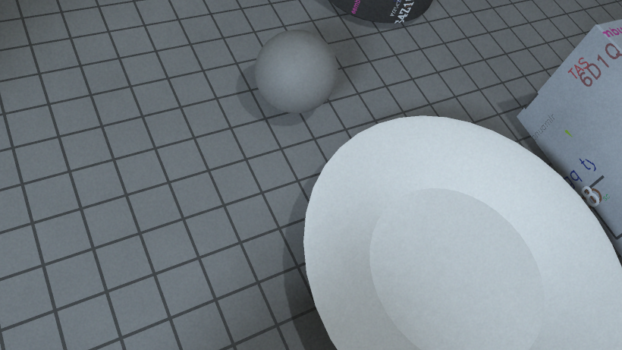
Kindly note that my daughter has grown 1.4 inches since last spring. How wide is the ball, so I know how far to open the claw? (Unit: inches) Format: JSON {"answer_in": 1.5}
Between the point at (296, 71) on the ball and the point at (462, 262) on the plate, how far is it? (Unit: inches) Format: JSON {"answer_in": 4.4}
